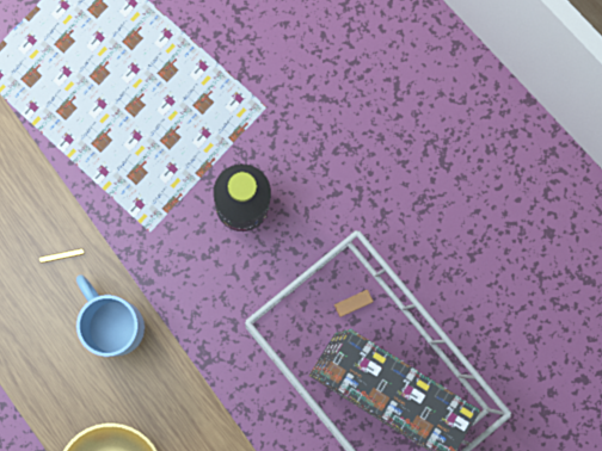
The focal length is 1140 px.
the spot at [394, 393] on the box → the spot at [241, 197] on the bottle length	27 cm
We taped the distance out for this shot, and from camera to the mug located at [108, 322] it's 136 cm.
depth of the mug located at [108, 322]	136 cm
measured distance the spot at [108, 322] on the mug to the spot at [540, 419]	53 cm
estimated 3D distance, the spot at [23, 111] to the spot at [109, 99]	11 cm
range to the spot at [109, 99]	140 cm
